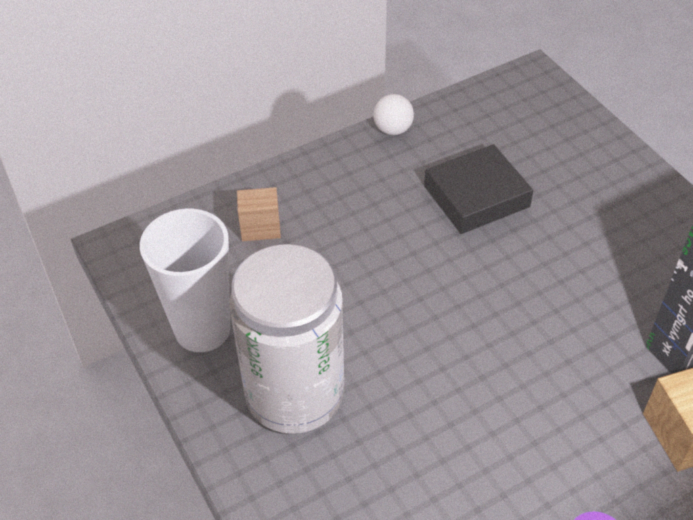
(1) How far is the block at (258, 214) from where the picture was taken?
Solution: 0.874m
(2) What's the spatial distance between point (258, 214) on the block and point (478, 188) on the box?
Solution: 0.203m
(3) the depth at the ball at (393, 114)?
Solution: 0.957m
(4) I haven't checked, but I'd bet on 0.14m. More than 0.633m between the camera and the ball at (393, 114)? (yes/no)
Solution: Yes
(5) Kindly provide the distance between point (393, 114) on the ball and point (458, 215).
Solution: 0.133m
